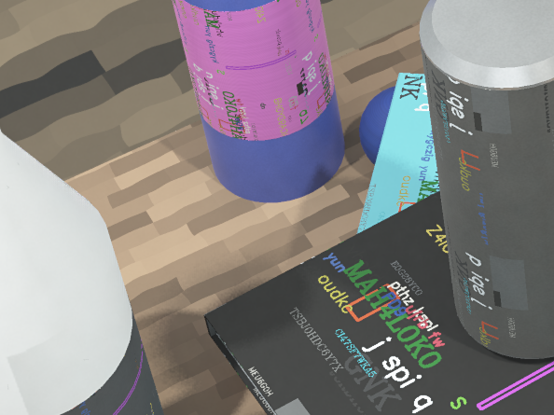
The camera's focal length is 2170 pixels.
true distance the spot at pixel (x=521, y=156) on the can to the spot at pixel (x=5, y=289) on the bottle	162 mm.
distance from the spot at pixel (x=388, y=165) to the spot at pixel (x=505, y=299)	121 mm.
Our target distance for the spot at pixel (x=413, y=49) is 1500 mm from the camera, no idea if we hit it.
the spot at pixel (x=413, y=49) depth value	1000 mm.
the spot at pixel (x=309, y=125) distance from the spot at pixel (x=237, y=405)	127 mm.
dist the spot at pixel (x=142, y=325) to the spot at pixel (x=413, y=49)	192 mm.
